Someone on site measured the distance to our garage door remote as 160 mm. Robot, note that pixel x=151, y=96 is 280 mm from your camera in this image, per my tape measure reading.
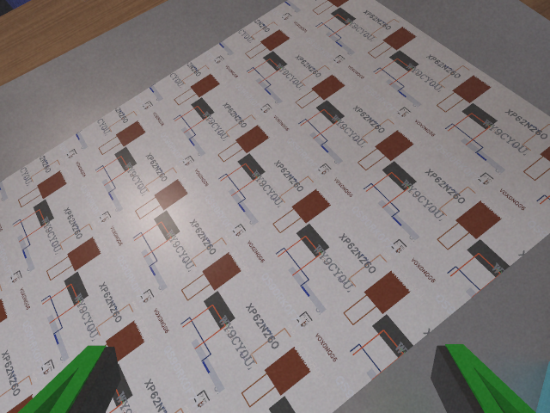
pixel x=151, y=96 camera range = 280 mm.
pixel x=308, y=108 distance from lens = 251 mm.
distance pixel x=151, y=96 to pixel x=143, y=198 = 84 mm.
